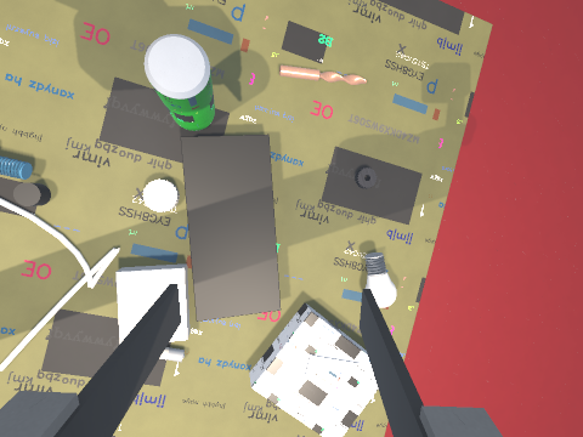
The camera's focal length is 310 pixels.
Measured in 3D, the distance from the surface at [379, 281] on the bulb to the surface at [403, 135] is 0.21m.
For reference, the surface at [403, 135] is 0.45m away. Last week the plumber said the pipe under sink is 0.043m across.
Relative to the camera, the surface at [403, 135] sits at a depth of 0.45m.
